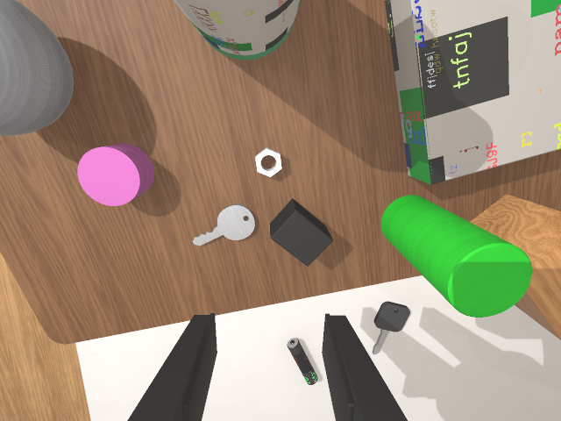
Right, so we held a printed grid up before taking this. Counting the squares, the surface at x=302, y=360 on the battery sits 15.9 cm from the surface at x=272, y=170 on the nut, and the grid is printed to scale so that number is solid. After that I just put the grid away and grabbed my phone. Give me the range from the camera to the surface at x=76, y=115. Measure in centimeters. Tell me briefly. 17.9 cm from the camera.
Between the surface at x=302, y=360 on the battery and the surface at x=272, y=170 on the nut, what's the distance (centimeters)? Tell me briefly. 15.9 cm
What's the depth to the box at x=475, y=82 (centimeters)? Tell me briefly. 15.5 cm from the camera.
